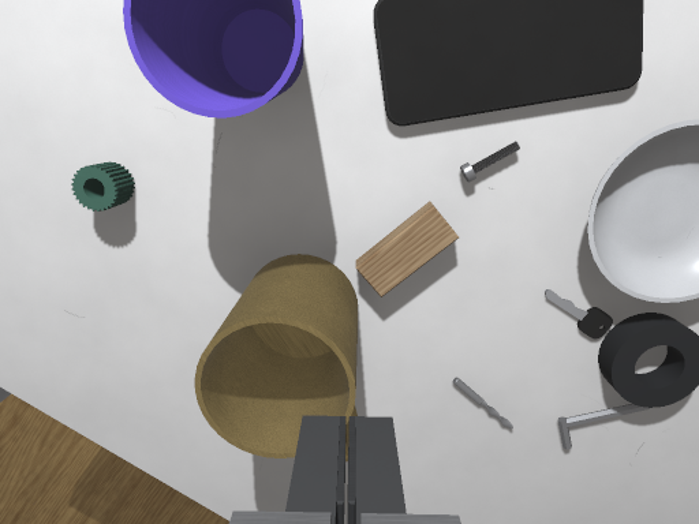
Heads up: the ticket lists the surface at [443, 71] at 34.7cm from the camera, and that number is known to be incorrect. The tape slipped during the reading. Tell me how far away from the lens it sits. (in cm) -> It's about 27.4cm away.
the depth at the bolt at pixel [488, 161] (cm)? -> I'd say 28.9cm.
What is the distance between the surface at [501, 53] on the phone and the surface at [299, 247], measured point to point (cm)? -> Somewhere around 16.8cm.
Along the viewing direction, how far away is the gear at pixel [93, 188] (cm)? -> Somewhere near 29.5cm.
